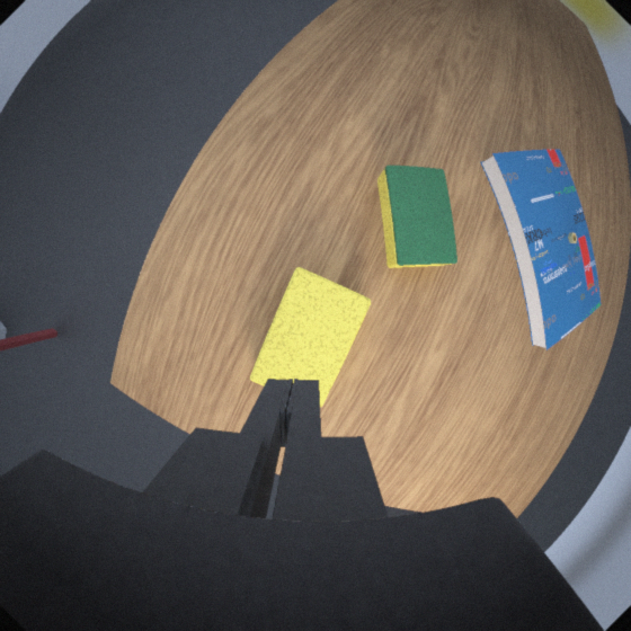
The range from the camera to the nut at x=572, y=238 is 8.6 in.
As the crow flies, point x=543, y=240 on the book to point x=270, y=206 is 12 in.
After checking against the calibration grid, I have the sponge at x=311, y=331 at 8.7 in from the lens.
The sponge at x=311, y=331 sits 8.7 in from the camera.
